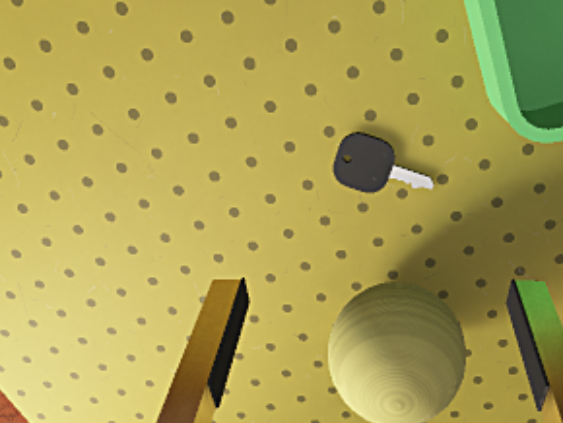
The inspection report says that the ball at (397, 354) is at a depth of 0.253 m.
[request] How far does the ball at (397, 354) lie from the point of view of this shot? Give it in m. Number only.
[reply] 0.253
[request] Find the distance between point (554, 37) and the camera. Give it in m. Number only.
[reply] 0.234
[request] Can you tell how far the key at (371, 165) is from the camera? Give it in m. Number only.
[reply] 0.288
